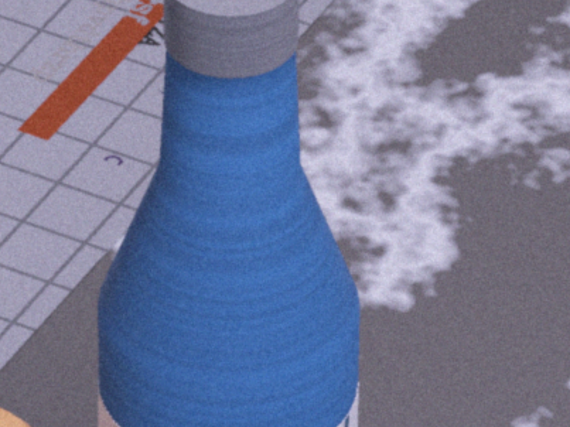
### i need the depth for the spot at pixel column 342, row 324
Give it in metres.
1.5 metres

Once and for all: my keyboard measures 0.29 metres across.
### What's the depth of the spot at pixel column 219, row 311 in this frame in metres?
1.5 metres

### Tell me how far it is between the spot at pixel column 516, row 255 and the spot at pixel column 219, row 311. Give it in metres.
0.3 metres

